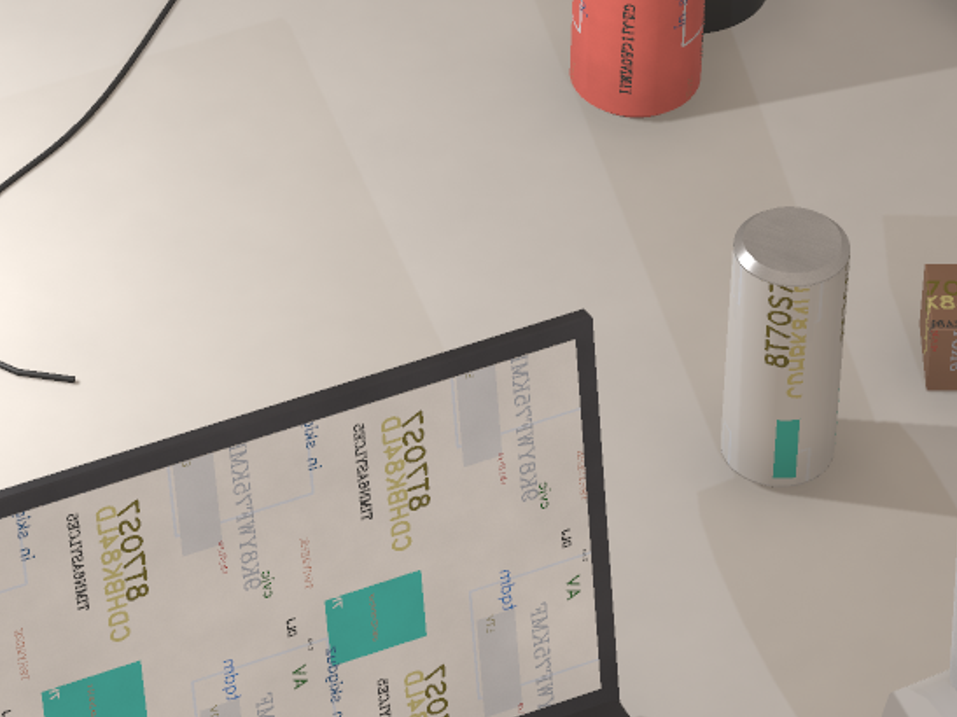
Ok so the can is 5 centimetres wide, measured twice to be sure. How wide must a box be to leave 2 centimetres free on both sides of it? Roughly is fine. It works out to 9 centimetres.
